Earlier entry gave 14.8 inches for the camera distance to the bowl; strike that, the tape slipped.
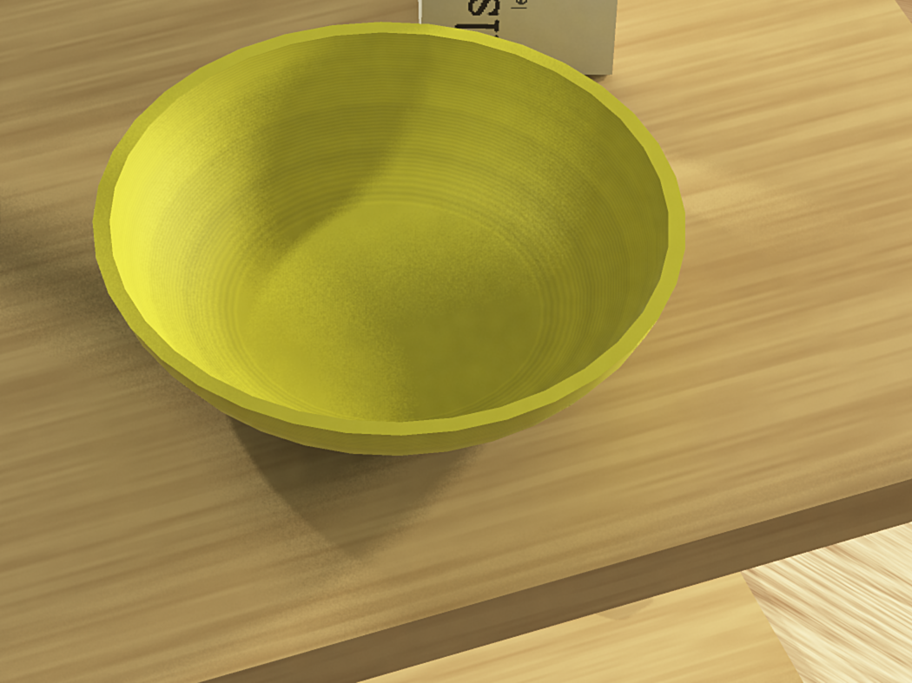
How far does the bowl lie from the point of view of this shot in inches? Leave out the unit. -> 26.2
